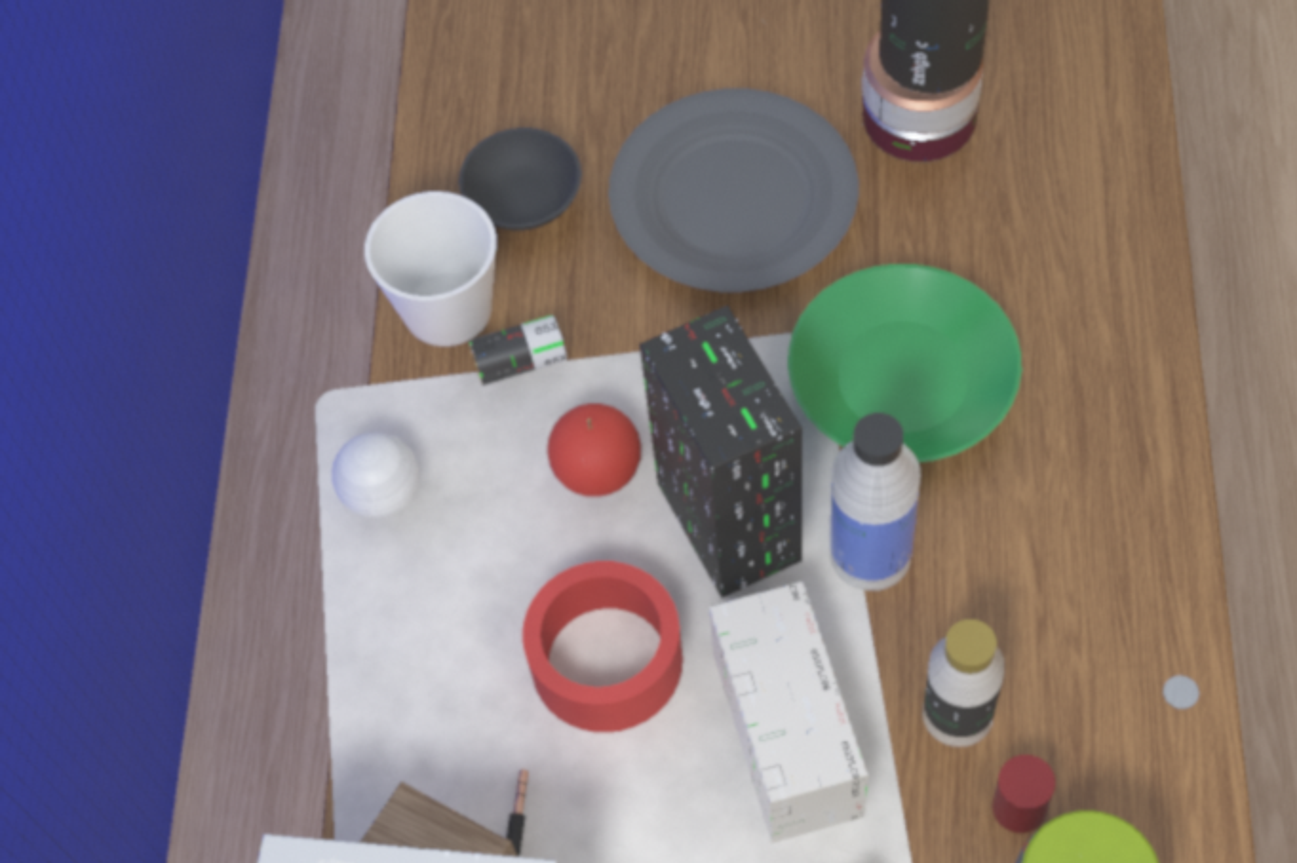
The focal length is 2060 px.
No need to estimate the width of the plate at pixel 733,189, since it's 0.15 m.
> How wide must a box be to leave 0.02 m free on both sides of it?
0.19 m
